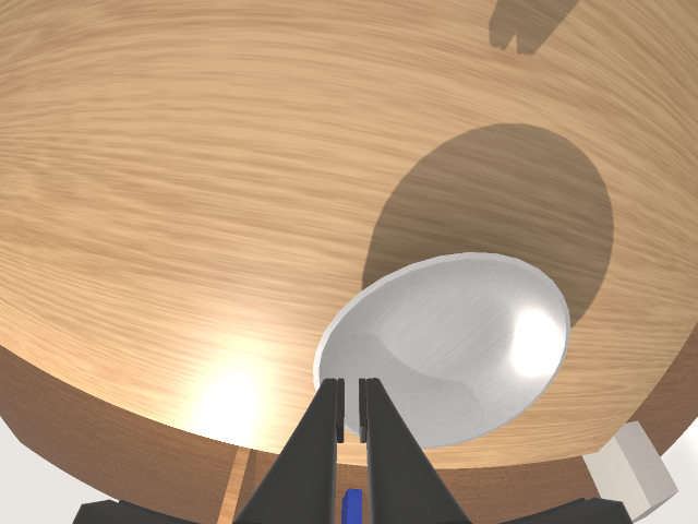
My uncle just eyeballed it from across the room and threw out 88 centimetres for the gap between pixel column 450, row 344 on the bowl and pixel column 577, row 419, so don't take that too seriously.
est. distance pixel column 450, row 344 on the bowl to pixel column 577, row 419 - 19.5 centimetres
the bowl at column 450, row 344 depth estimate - 18.1 centimetres
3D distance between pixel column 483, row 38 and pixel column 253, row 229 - 14.4 centimetres
